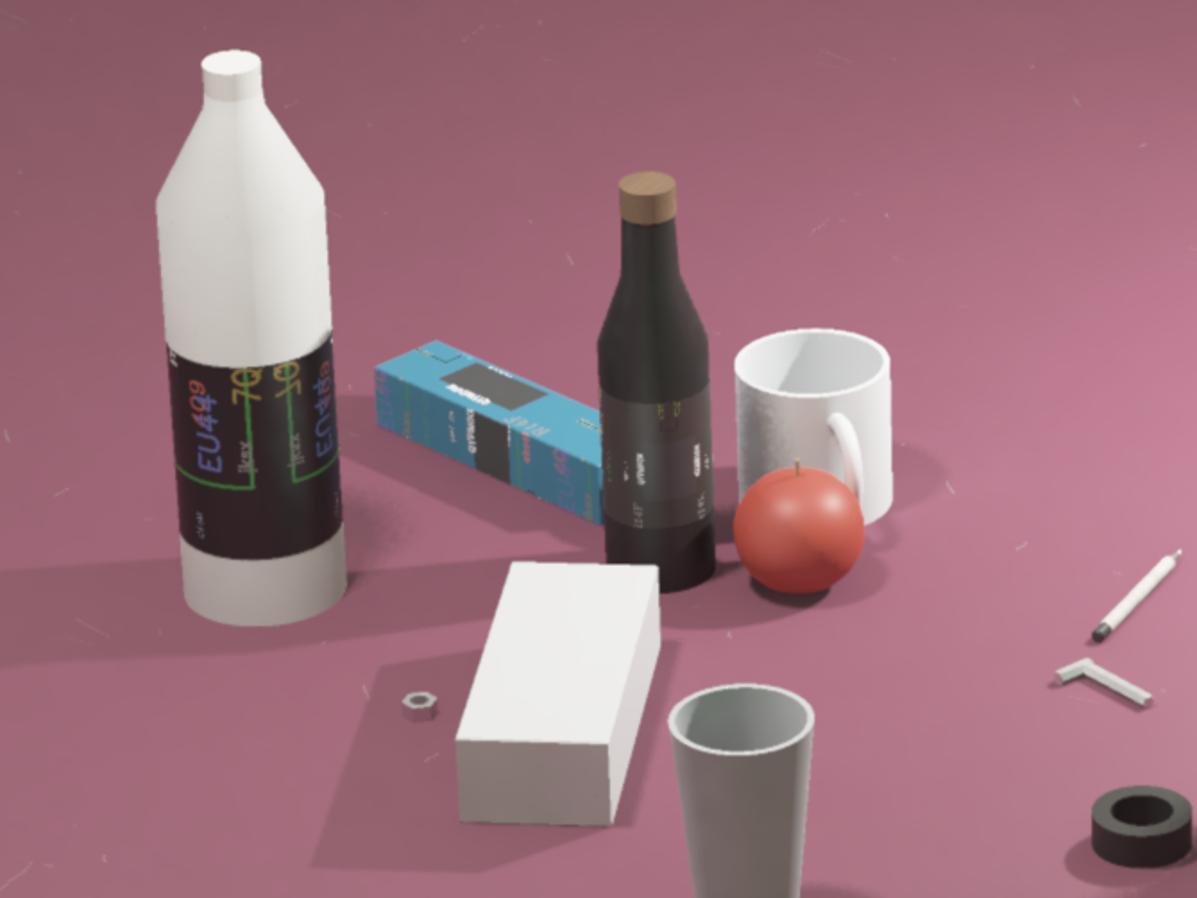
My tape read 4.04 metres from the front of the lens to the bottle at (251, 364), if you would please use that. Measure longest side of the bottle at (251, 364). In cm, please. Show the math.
Distance = 404.0 cm (as stated)
Endpoints: (229, 52), (269, 625)
Size in pixels = √((269 − 229)² + (625 − 52)²) = 574 px
Focal length ≈ 6650 px
Real size = distance × size in pixels / focal length = 404.0 × 574 / 6650 = 34.9 cm
